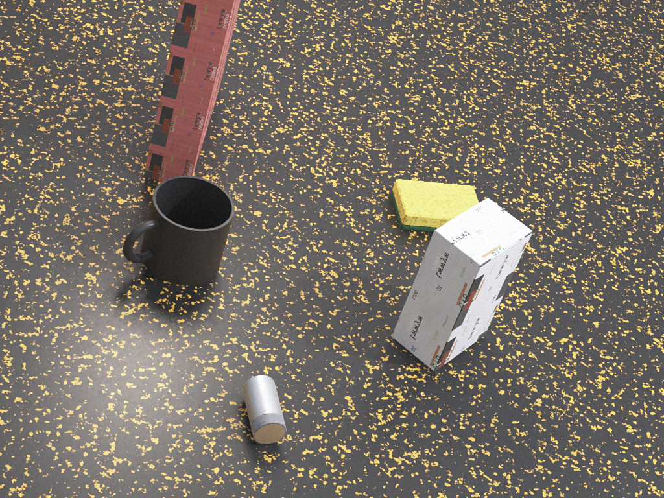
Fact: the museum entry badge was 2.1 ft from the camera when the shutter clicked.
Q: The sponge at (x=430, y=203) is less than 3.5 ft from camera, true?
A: no
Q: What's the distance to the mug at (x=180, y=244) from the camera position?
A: 4.8 ft
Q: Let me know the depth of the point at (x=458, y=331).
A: 4.8 ft
